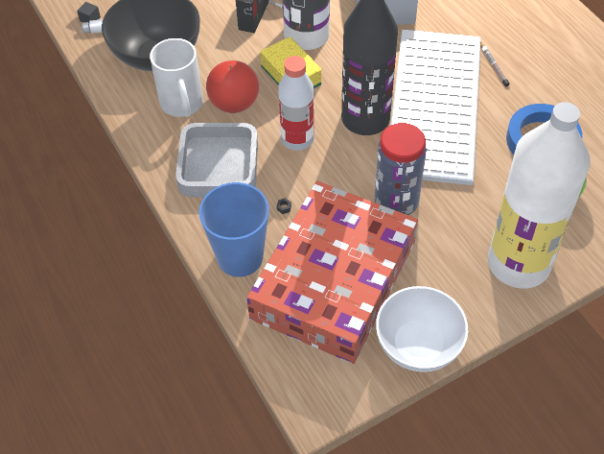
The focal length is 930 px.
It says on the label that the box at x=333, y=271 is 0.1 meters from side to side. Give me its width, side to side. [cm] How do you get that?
Actual size ~ 10.0 cm (from the question)
No estimate is needed, so the answer is 10.0 cm.
